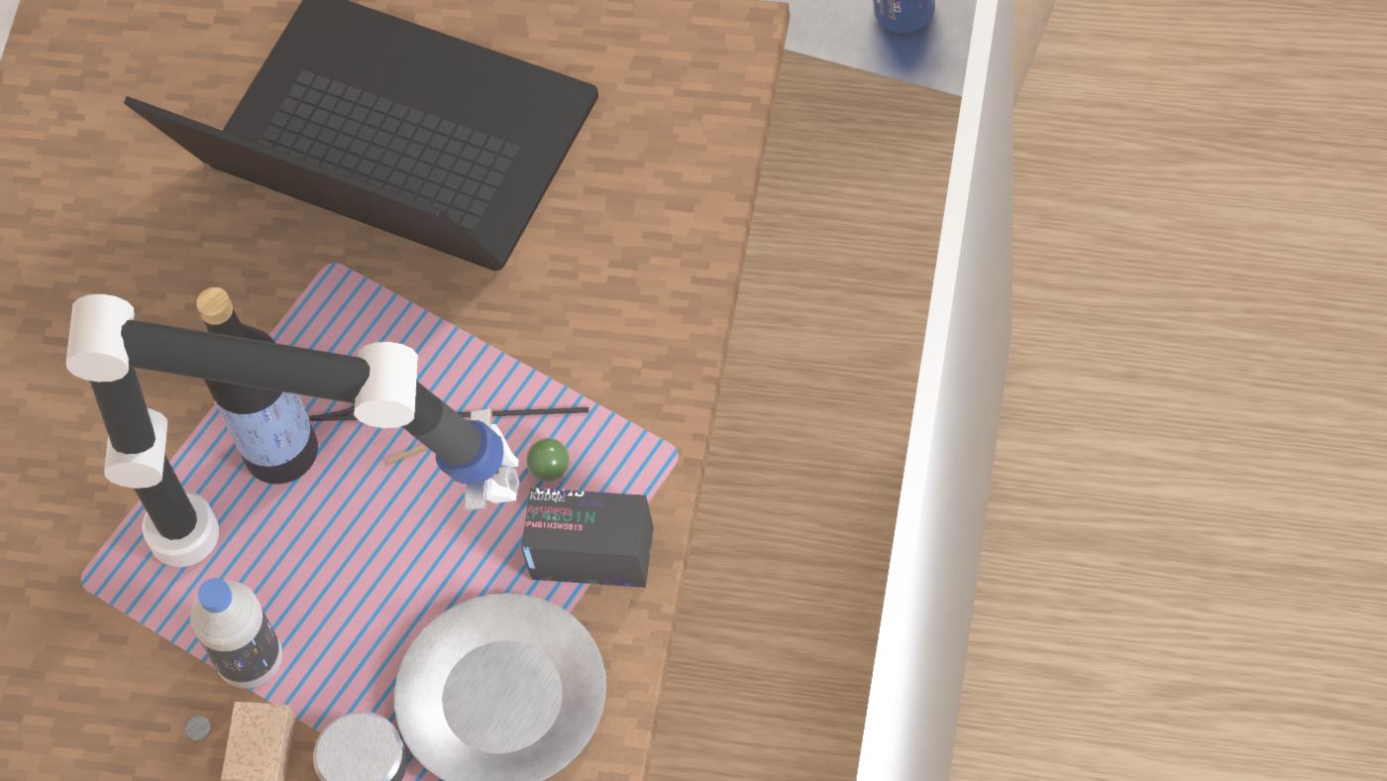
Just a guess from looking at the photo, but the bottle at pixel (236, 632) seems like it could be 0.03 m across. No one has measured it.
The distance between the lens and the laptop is 3.21 m.
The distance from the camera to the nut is 2.89 m.
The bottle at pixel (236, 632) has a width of 0.06 m.
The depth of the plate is 2.91 m.
